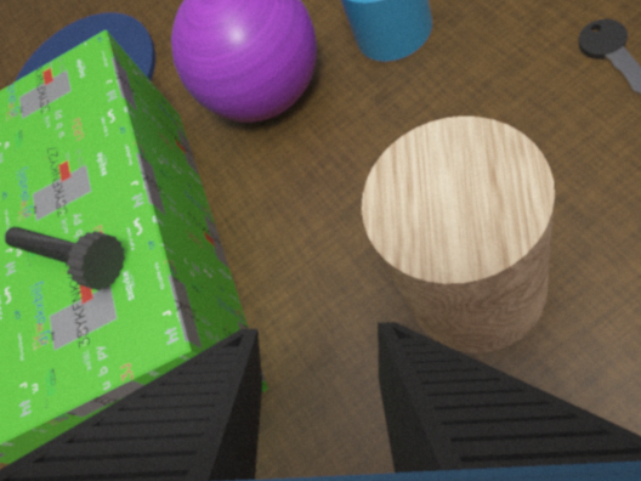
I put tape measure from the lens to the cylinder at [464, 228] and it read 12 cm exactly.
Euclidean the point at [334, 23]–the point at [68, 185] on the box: 12 cm.
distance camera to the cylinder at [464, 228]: 12 cm.
